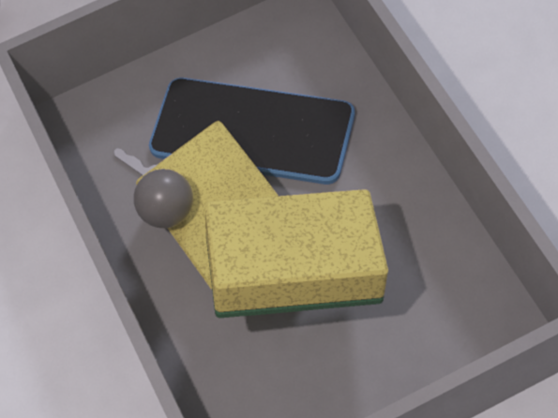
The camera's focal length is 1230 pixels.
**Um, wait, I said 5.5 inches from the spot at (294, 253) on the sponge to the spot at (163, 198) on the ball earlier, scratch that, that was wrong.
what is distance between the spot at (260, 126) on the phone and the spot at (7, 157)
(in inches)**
approx. 7.6 inches

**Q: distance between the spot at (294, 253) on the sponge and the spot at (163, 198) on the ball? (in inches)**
approx. 4 inches

